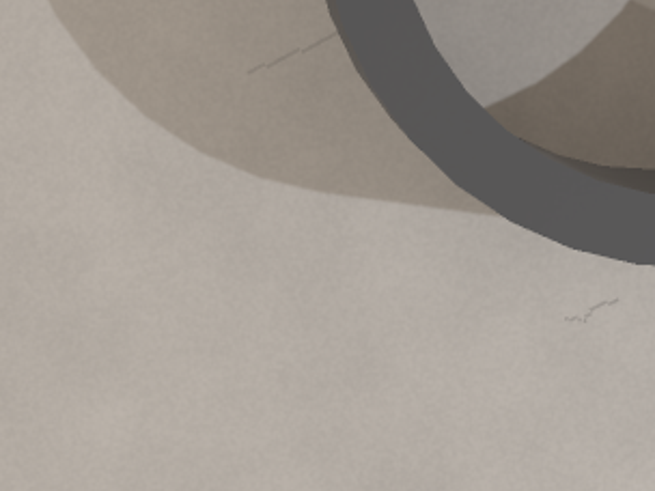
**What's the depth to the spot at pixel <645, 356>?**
about 22.1 cm

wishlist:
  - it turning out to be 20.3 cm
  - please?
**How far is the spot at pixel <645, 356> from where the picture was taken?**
about 22.1 cm

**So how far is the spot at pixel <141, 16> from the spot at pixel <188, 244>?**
about 3.2 cm

